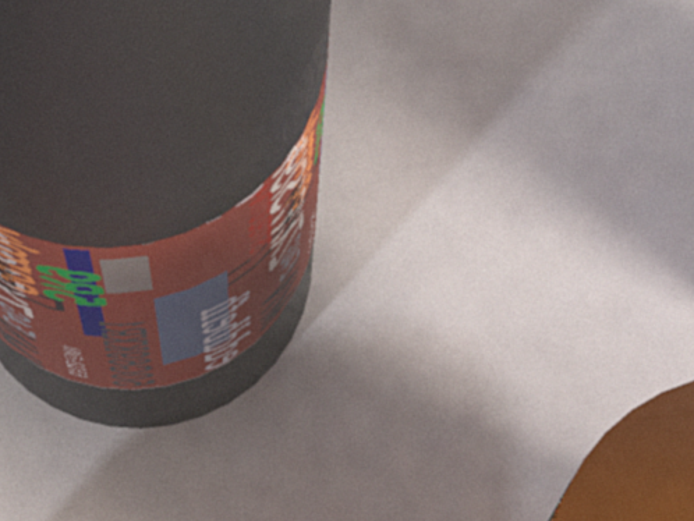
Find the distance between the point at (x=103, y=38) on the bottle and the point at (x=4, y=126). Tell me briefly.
Approximately 0.027 m.
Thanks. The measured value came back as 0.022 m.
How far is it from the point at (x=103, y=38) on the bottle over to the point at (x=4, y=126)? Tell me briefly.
Straight line: 0.022 m.
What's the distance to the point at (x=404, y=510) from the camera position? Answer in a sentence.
The camera is 0.508 m from the point at (x=404, y=510).
